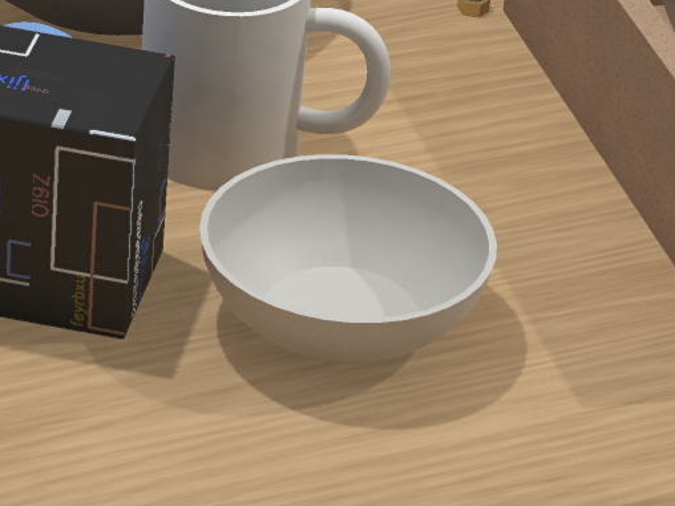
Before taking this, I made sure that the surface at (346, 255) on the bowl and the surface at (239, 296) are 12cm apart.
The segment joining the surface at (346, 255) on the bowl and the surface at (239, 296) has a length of 12cm.
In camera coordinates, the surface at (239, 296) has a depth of 177cm.
